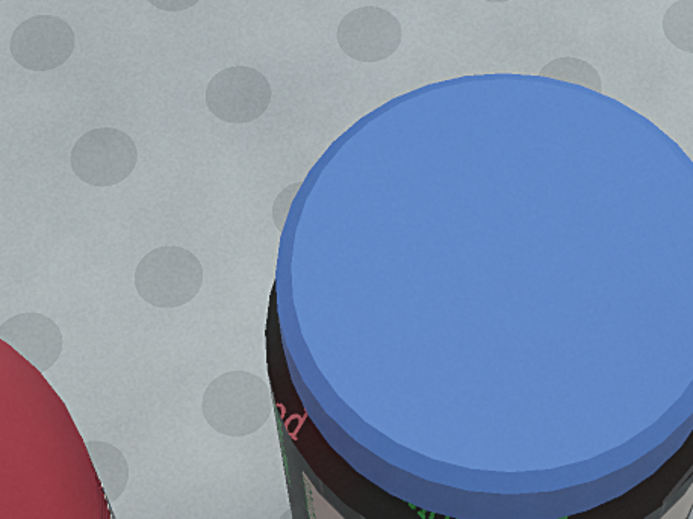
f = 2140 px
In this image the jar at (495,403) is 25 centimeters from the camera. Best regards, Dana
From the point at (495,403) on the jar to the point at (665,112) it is 19.2 centimeters.
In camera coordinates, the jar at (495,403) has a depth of 25 centimeters.
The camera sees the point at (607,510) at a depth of 26.2 centimeters.
